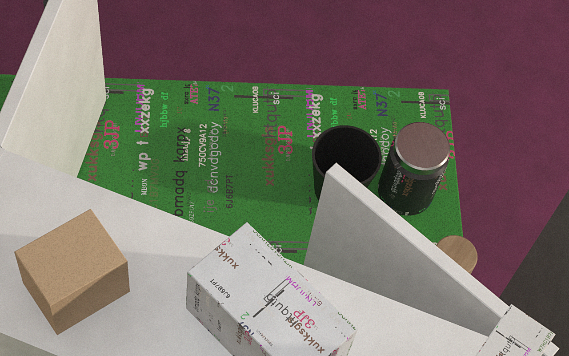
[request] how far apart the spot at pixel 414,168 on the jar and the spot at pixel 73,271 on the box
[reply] 49.9 cm
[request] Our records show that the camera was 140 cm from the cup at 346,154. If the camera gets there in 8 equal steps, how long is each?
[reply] 17.5 cm
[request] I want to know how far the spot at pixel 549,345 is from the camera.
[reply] 100.1 cm
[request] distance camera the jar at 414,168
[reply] 130.8 cm
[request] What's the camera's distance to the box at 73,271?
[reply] 92.5 cm
